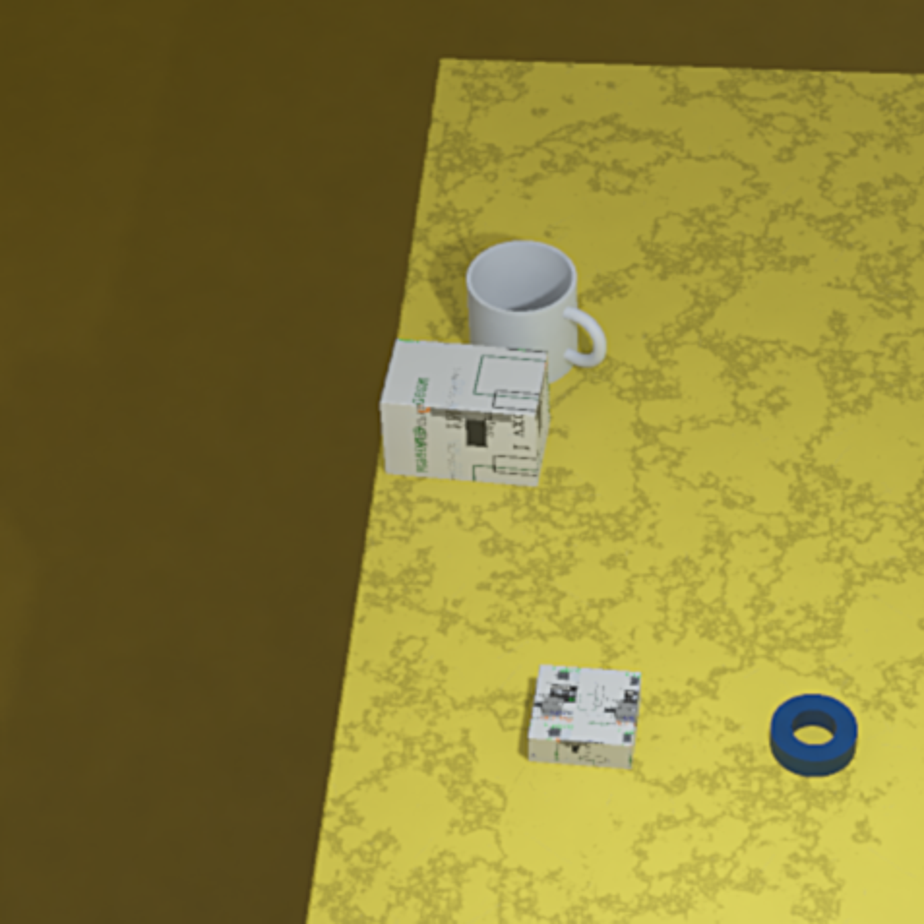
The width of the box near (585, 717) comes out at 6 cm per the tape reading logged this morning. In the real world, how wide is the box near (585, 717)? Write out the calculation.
Real span = 6.0 cm (given)
Answer: 6.0 cm
